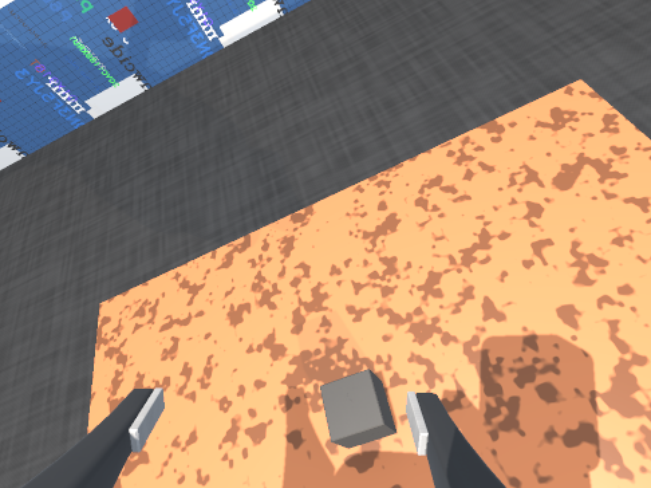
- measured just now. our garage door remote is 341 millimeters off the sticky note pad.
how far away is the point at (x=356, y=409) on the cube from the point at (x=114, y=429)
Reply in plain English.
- I get 108 millimeters.
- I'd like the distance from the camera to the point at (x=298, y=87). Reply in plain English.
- Its depth is about 376 millimeters.
